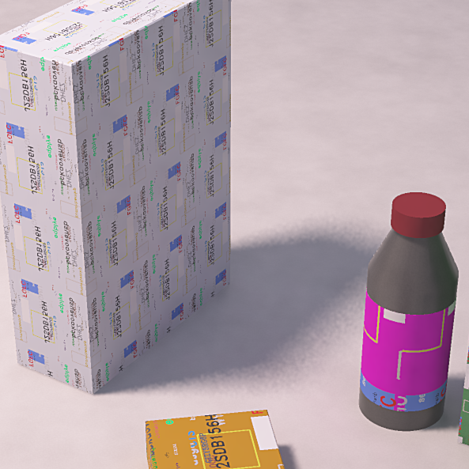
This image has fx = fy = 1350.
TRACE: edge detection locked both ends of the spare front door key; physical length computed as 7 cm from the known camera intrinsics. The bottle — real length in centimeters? roughly 15 cm
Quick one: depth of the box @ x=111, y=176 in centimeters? roughly 78 cm
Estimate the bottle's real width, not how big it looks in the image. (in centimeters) roughly 5 cm
